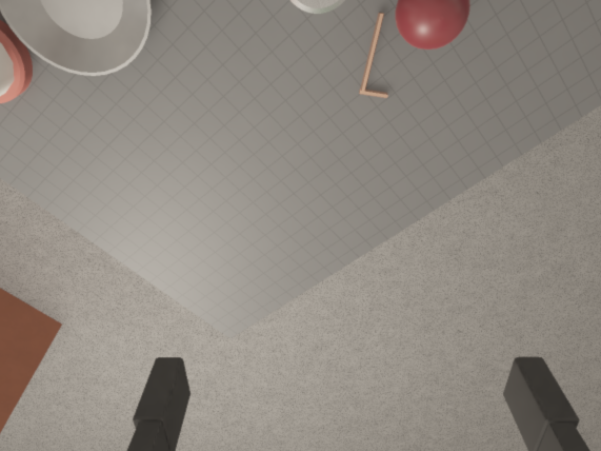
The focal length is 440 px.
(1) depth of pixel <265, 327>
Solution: roughly 2024 millimetres
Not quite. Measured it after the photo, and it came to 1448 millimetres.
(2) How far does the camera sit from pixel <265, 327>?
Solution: 1448 millimetres
